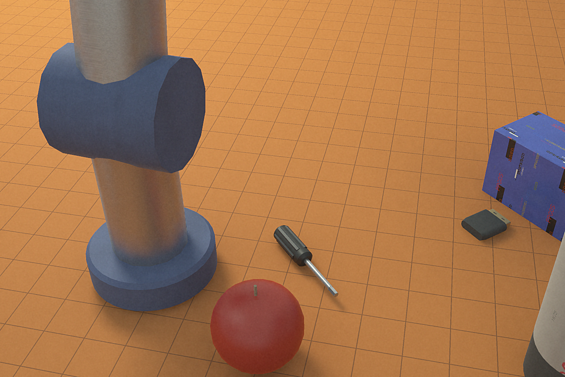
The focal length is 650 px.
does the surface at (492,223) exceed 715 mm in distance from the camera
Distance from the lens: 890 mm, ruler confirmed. Yes
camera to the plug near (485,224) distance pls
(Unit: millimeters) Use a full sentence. In camera coordinates, the plug near (485,224) has a depth of 888 mm.
